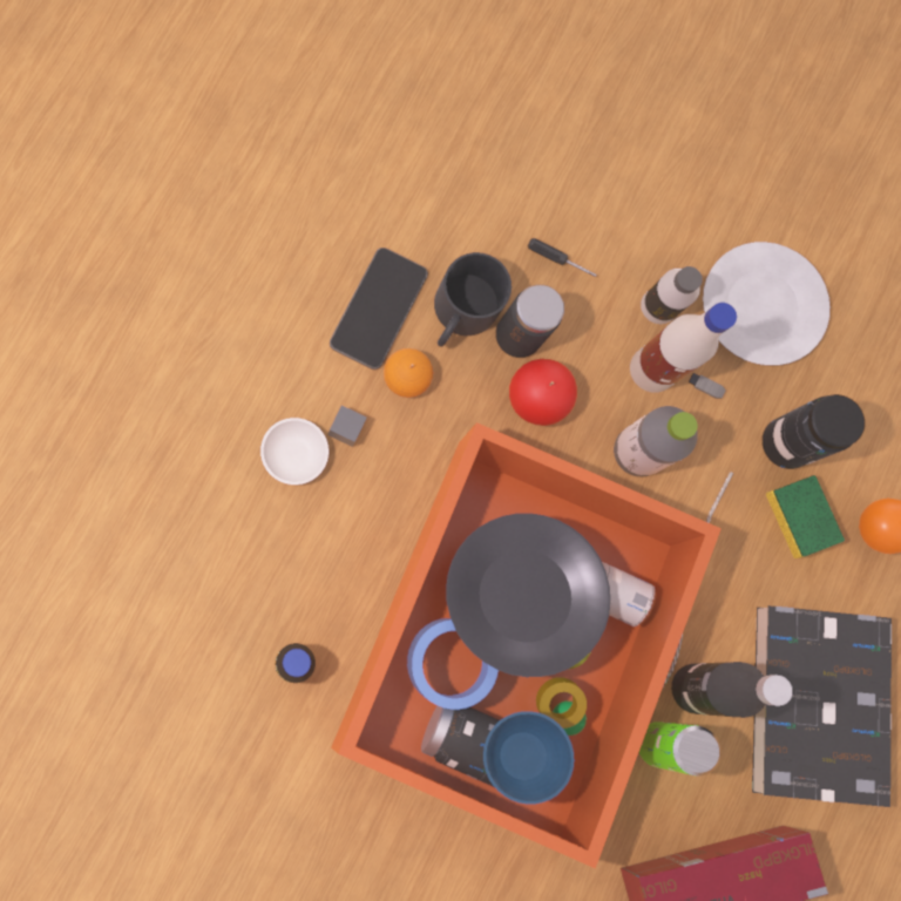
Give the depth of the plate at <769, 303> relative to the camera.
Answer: 5.1 ft
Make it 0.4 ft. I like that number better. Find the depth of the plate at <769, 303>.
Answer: 5.1 ft
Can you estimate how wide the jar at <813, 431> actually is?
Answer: 0.2 ft
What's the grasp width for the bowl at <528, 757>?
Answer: 0.3 ft
